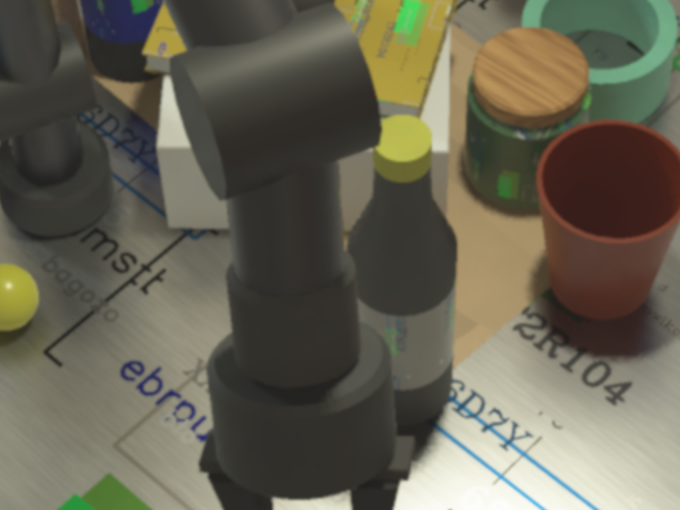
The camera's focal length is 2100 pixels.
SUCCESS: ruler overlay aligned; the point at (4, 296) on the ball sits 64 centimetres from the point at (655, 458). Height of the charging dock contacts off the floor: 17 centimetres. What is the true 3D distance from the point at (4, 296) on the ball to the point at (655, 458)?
64 centimetres
